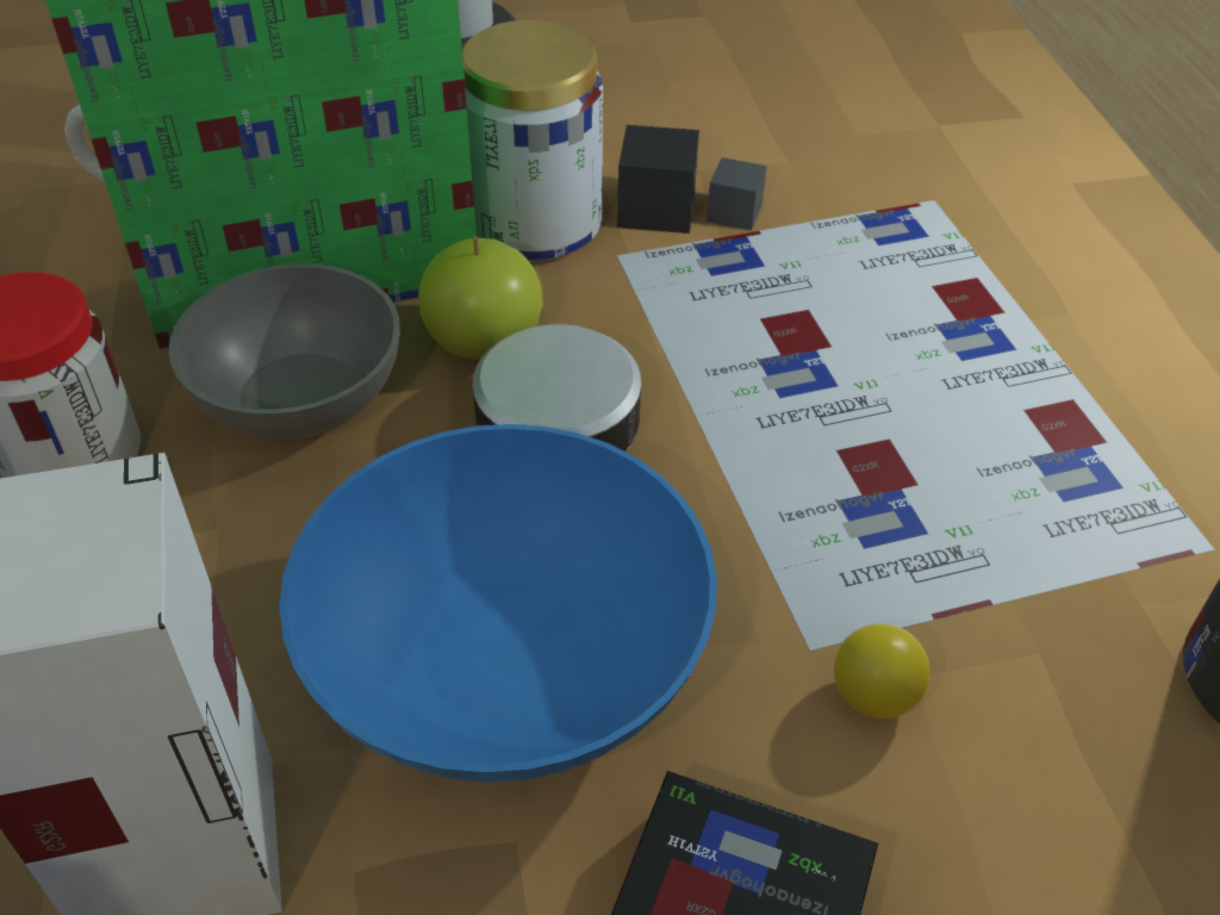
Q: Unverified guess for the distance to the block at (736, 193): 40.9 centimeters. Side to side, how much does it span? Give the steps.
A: Depth ≈ 76.6 cm
Opposite edges: (709, 188), (761, 198)
Size in pixels = √((761 − 709)² + (198 − 188)²) = 53 px
Focal length ≈ 1270 px
True size = depth × size in pixels / focal length = 76.6 × 53 / 1270 = 3.2 cm
